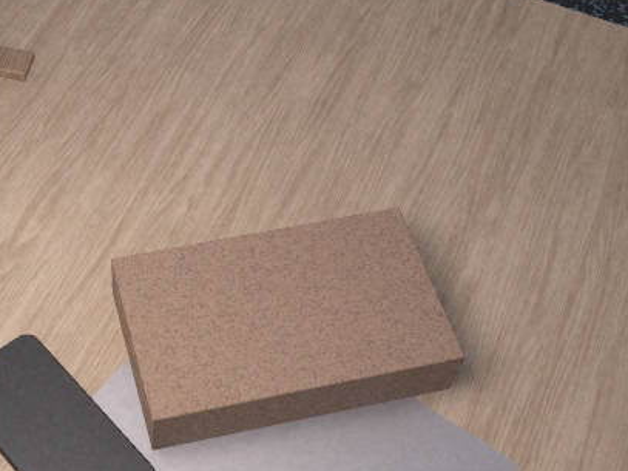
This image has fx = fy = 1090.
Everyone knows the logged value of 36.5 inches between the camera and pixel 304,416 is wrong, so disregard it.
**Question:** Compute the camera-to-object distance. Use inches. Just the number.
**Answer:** 31.3

